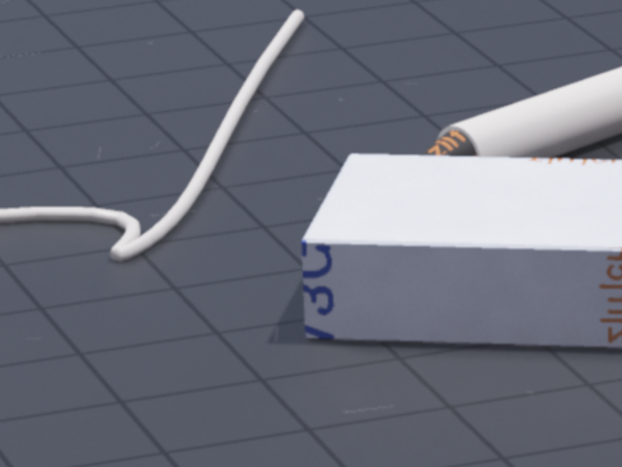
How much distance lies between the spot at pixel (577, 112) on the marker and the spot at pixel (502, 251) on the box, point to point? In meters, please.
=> 0.16 m.
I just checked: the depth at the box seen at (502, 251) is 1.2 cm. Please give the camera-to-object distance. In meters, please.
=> That 1.2 cm doesn't fit this picture. I'd estimate 1.25 m.
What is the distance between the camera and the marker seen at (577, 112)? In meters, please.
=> 1.4 m.
